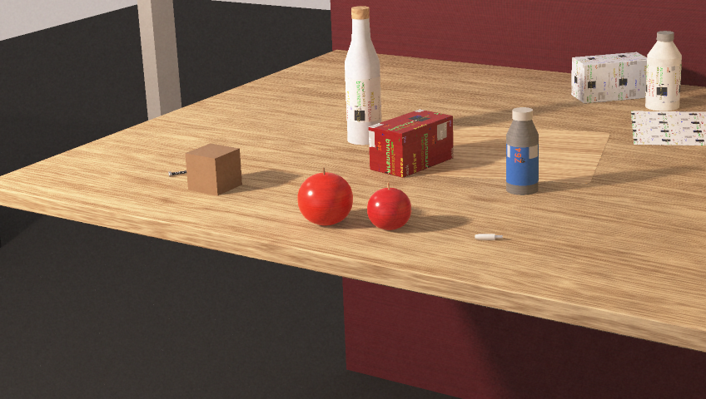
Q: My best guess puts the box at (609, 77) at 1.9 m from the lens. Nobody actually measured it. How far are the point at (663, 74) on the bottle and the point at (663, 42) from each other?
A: 0.06 m
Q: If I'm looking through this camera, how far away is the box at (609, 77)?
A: 2.42 m
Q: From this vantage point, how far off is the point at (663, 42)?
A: 2.33 m
